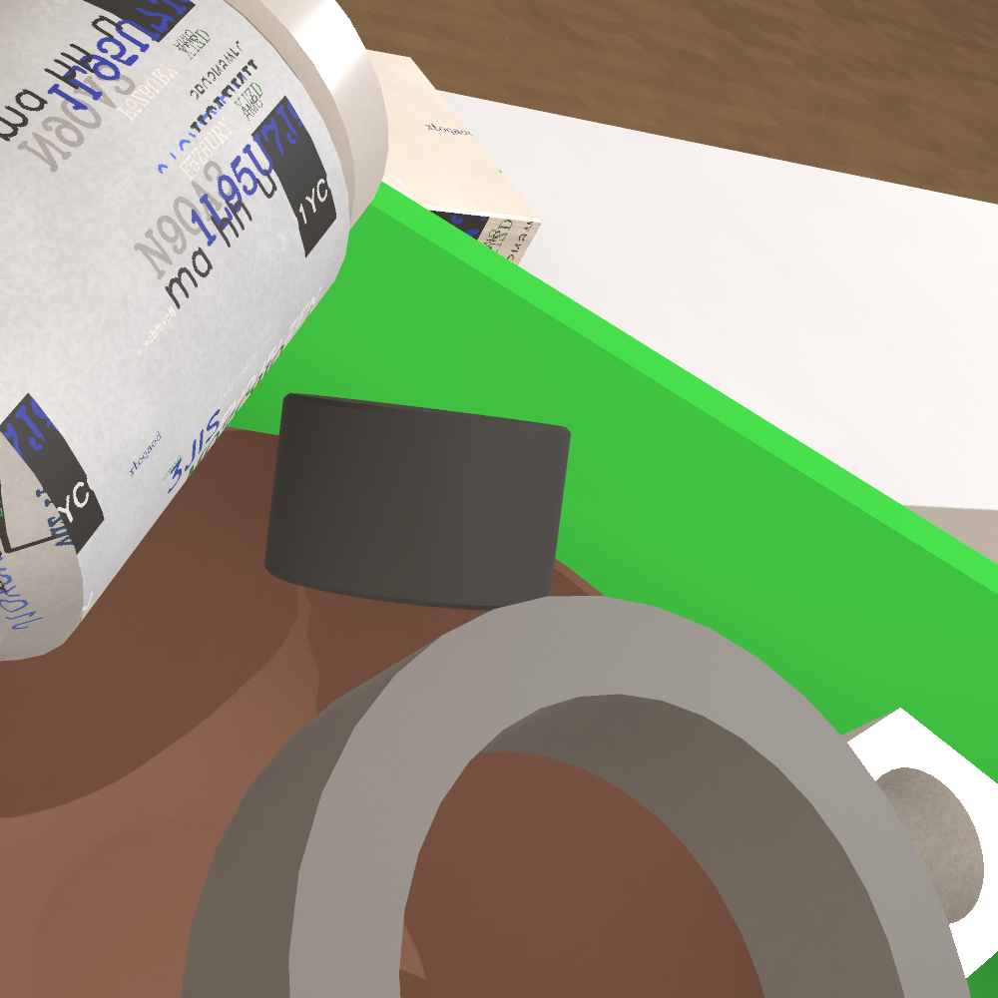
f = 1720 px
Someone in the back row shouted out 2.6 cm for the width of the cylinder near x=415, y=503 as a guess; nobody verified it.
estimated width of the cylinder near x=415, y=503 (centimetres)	3
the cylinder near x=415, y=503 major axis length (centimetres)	4.7
